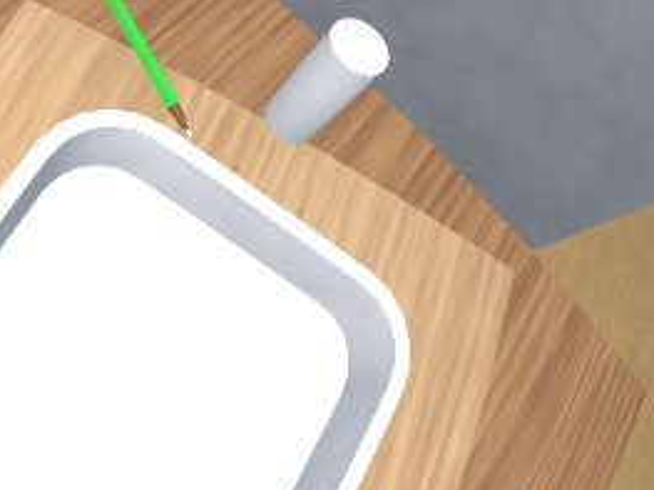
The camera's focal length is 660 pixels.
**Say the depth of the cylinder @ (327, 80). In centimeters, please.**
29.9 centimeters.

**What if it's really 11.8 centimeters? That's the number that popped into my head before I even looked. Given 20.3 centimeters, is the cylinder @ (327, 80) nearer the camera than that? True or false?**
False.

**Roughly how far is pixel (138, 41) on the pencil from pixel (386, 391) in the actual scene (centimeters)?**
21.2 centimeters.

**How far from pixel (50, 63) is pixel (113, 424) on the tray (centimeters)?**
18 centimeters.

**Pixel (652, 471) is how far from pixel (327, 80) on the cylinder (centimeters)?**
197.6 centimeters.

